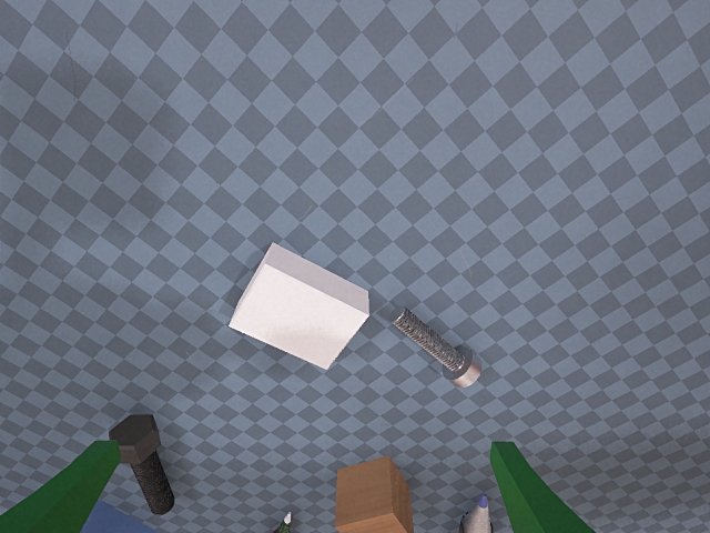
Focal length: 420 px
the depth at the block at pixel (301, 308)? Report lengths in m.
0.147 m
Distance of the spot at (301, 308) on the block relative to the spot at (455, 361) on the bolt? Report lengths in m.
0.066 m
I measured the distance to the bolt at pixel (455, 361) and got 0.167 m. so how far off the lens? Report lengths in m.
0.167 m
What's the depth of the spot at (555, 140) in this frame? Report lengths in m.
0.134 m
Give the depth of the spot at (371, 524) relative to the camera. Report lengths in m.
0.194 m
